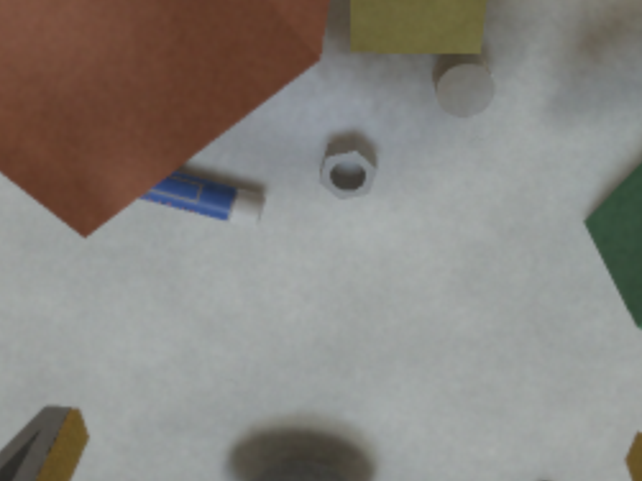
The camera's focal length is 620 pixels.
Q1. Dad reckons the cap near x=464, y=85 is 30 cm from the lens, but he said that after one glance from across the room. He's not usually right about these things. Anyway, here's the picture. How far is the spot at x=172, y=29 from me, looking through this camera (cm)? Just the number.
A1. 10.9

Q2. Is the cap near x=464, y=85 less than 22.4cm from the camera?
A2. yes

